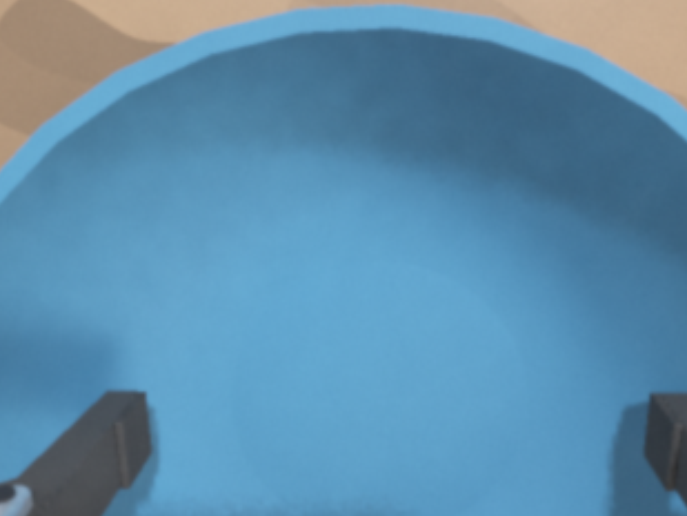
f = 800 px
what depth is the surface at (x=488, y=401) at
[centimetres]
Approx. 16.9 cm
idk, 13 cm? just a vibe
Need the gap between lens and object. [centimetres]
Approx. 16.9 cm
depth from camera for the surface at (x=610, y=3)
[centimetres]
Approx. 15.5 cm
